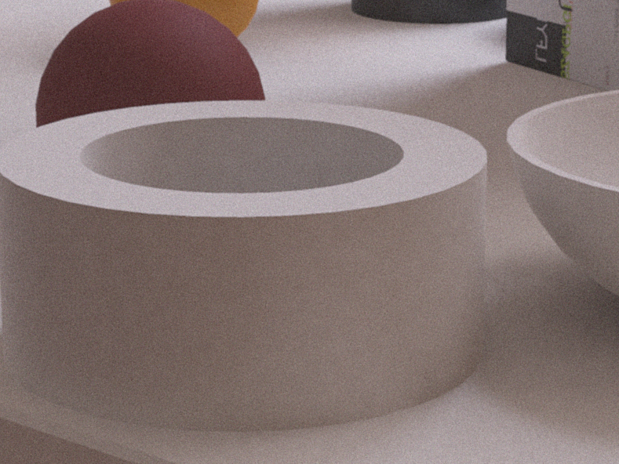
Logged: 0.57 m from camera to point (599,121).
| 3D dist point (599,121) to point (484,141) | 0.135 m |
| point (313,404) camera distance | 0.451 m |
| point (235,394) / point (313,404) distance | 0.017 m |
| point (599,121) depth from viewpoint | 0.57 m |
